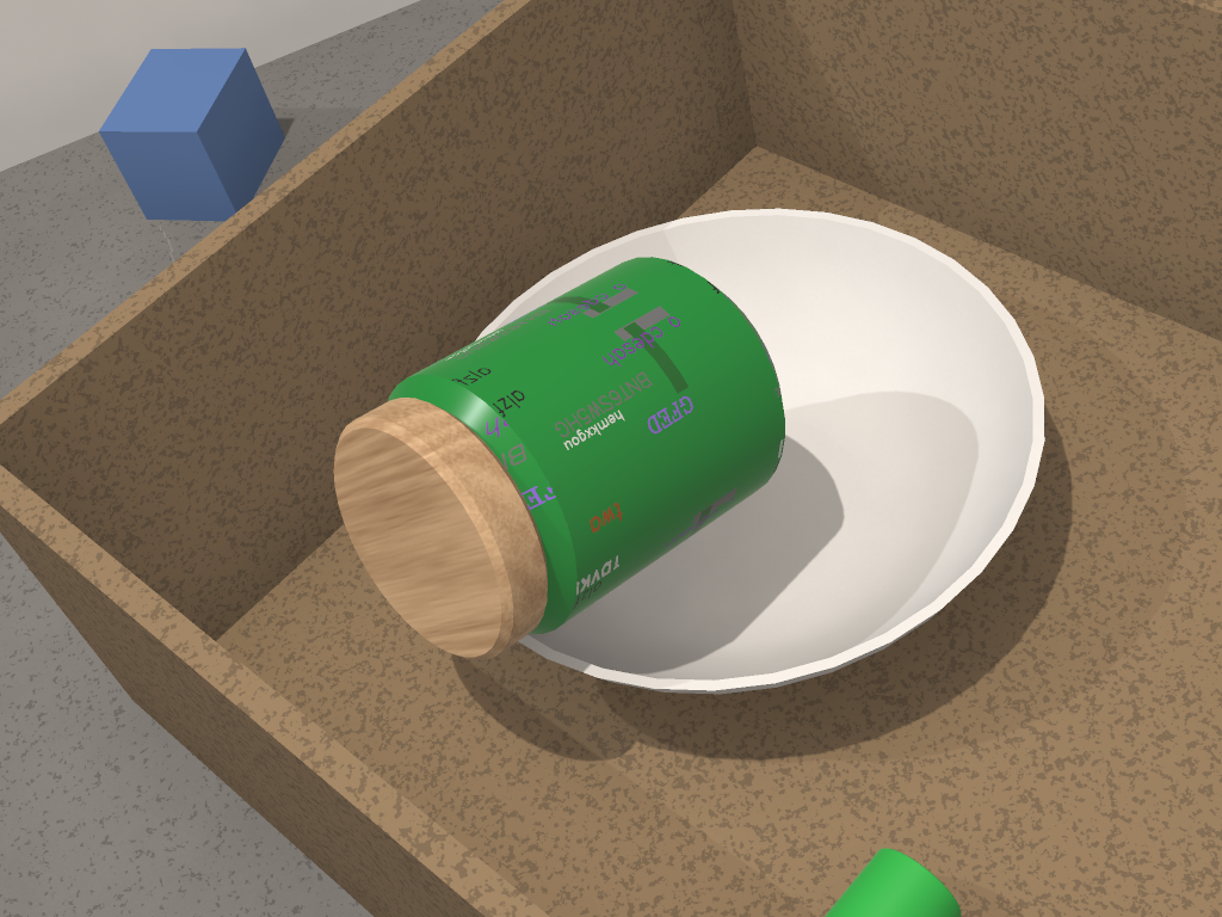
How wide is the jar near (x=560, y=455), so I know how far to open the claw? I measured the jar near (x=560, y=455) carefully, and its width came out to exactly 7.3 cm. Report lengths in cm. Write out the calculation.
Real size = 7.3 cm (from the question)
No estimate is needed, so the answer is 7.3 cm.
